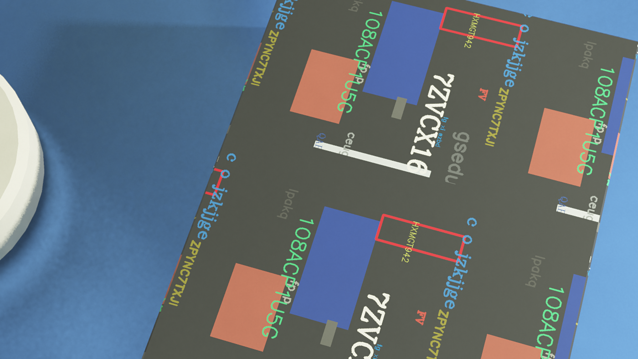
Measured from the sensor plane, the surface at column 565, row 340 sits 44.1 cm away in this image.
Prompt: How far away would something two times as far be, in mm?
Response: 882 mm.

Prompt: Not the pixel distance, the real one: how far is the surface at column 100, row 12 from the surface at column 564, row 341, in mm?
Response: Roughly 289 mm.

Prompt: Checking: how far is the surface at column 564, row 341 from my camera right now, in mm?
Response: Roughly 441 mm.

